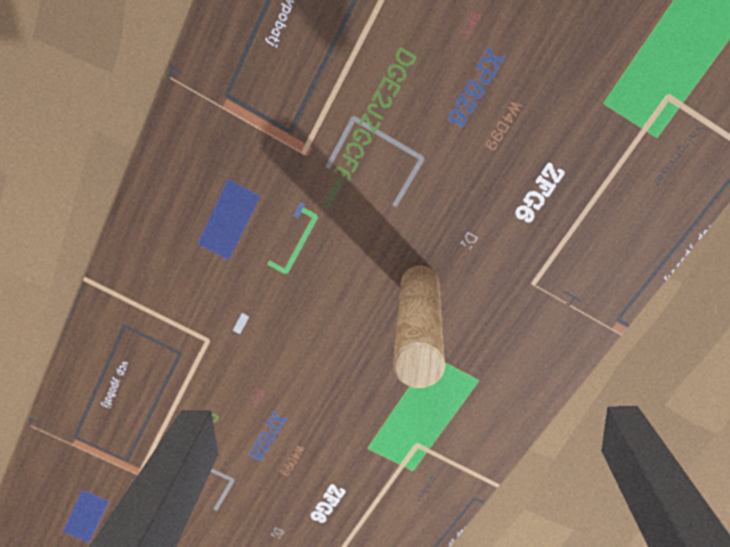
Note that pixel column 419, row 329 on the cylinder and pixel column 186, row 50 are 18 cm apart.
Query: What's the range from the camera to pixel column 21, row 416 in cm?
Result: 38.7
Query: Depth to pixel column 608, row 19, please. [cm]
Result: 26.8
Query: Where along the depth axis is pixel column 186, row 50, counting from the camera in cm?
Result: 29.3
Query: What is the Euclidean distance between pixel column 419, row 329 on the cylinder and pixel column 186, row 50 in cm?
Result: 18
